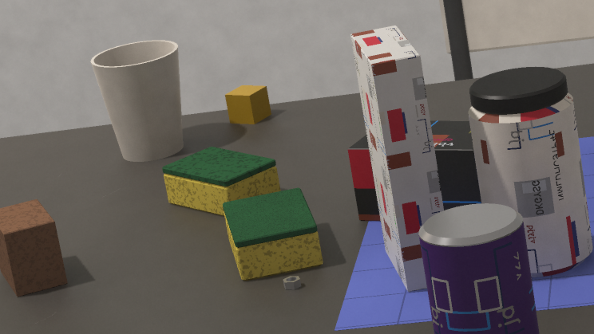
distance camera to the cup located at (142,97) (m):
2.21
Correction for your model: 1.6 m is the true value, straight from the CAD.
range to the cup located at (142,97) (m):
1.6
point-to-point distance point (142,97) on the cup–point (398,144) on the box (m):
0.36
